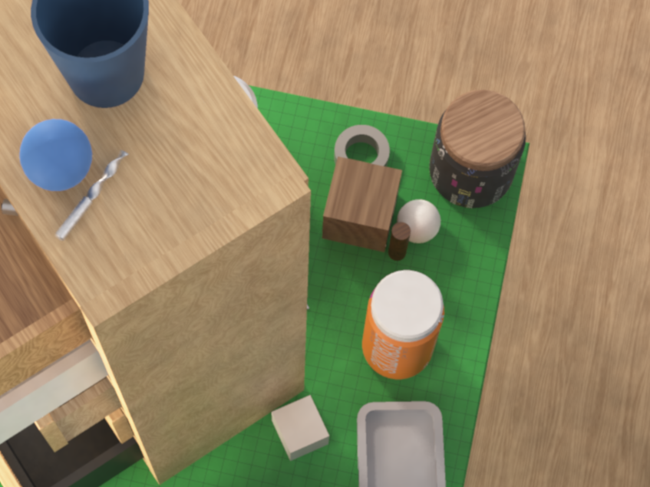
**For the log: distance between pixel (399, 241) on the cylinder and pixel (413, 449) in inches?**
7.3 inches

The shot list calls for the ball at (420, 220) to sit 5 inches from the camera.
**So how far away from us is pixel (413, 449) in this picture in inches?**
54.2 inches

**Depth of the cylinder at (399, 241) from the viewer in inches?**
54.6 inches

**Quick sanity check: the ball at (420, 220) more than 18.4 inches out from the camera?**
Yep

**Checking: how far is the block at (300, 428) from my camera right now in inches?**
53.1 inches

